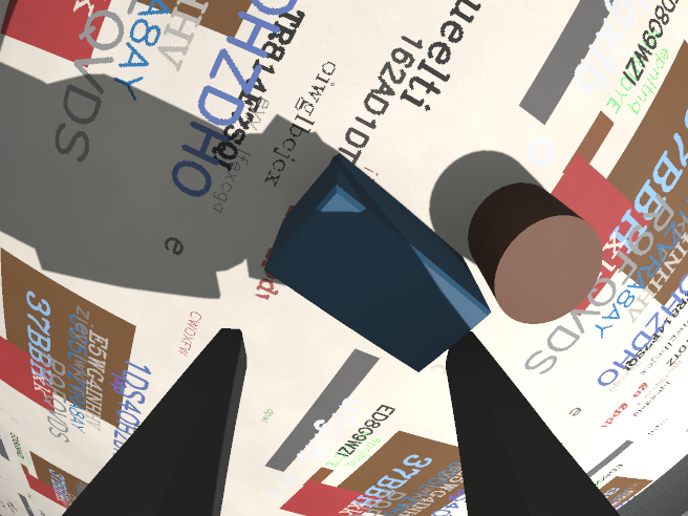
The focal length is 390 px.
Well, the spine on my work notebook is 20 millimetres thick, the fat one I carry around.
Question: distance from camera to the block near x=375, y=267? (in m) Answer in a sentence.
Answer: The distance from the camera to the block near x=375, y=267 is 0.098 m.

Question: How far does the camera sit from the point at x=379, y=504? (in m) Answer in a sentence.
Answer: The depth of the point at x=379, y=504 is 0.225 m.

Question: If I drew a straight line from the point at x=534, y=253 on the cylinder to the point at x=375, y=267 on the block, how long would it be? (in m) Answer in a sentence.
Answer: In the real scene, the point at x=534, y=253 on the cylinder and the point at x=375, y=267 on the block are separated by 0.046 m, point to point.

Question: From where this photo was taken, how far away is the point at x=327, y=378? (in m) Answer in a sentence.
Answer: The camera is separated from the point at x=327, y=378 by 0.166 m.

